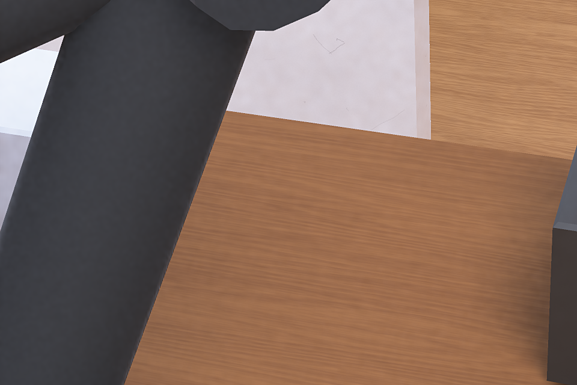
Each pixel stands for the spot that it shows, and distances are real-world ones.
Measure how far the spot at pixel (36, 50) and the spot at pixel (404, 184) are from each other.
20.2 centimetres.
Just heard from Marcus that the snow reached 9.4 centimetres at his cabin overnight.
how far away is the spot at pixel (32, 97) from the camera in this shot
98.5 centimetres.
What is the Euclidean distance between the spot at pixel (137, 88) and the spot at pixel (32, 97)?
35.1 centimetres.
